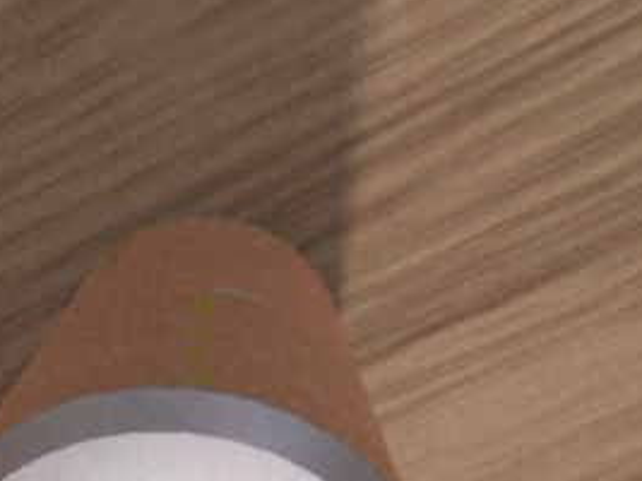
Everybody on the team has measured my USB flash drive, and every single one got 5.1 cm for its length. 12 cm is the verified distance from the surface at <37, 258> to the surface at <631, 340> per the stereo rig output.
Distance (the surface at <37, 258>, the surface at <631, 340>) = 12 cm
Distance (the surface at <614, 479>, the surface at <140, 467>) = 13 cm
